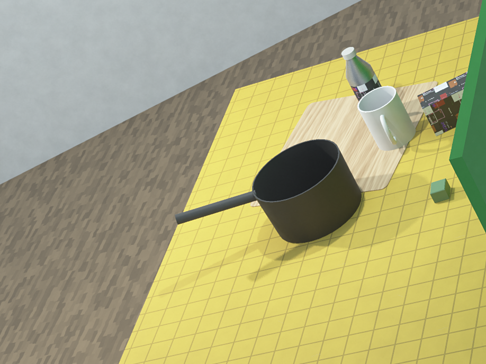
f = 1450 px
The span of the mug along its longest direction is 0.14 metres.
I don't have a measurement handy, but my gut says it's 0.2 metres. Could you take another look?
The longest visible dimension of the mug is 0.14 metres.
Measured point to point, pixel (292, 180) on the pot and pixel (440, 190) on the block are 0.38 metres apart.
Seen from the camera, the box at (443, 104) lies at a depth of 3.03 metres.
